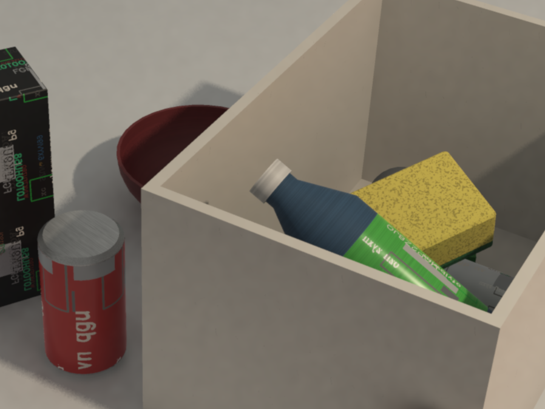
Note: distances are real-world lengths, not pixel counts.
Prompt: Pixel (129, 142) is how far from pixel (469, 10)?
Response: About 33.9 cm

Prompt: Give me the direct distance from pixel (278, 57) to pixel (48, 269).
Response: About 54.2 cm

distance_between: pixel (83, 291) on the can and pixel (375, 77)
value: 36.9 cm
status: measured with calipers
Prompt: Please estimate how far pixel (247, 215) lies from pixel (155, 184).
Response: About 17 cm

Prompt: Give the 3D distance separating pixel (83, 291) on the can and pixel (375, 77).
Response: 36.9 cm

